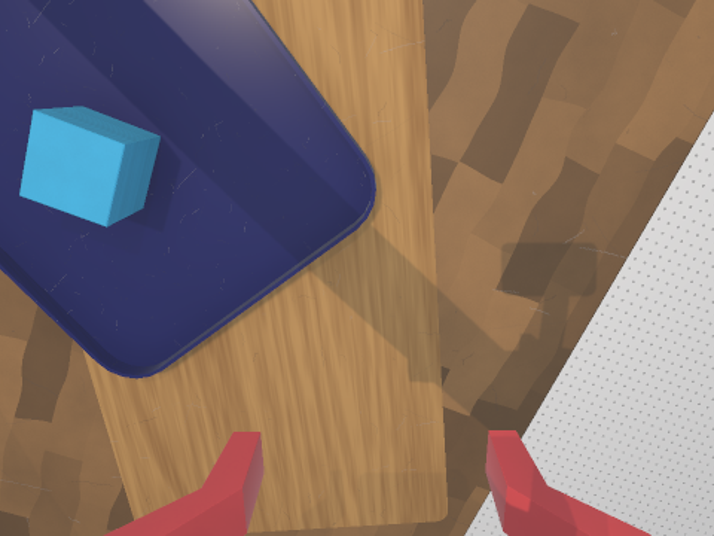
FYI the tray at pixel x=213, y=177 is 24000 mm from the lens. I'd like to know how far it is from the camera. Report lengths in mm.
It looks closer to 336 mm, so I'd double-check that 24000 mm.
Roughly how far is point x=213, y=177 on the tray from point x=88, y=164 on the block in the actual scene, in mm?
~72 mm
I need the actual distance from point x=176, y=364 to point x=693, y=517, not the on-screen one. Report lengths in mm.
~1766 mm
